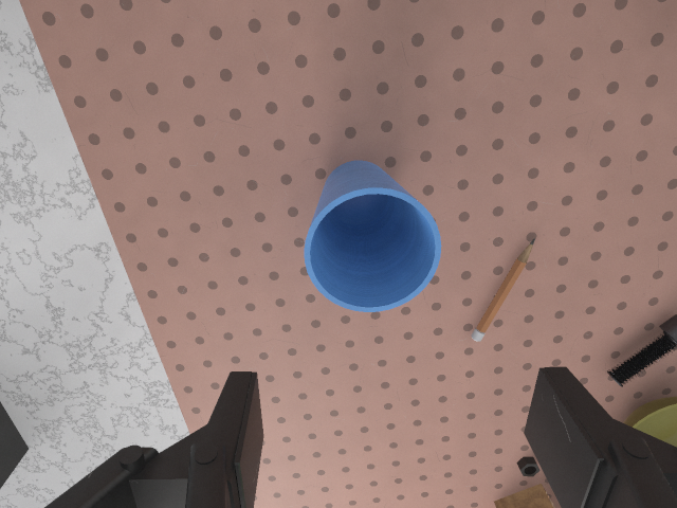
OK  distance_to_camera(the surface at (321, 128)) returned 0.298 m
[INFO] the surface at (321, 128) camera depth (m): 0.298
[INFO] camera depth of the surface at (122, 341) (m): 1.421
